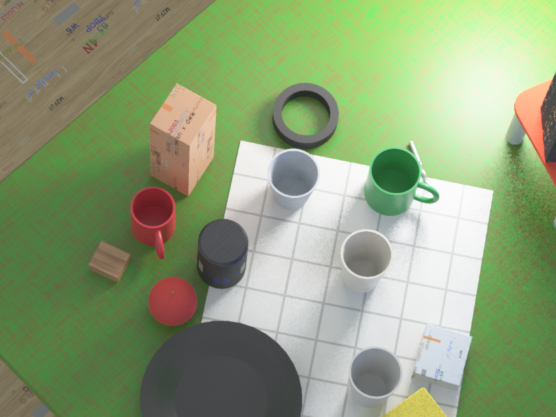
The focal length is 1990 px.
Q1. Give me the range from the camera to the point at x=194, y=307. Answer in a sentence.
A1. The range from the camera to the point at x=194, y=307 is 2.94 m.

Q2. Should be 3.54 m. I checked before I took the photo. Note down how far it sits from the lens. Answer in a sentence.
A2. The range from the camera to the point at x=194, y=307 is 3.54 m.

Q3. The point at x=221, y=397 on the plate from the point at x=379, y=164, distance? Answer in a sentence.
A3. A string stretched from the point at x=221, y=397 on the plate to the point at x=379, y=164 would measure 0.52 m.

